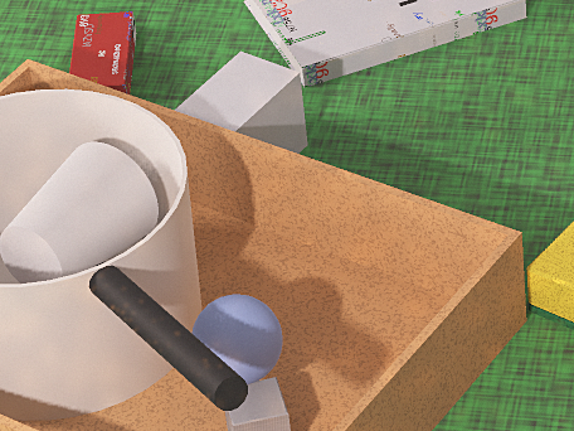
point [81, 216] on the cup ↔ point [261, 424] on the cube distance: 0.2 metres.
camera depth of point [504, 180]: 2 metres.
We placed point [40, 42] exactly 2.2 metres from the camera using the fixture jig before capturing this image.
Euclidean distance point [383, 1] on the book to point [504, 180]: 0.2 metres.
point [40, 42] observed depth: 2.2 metres.
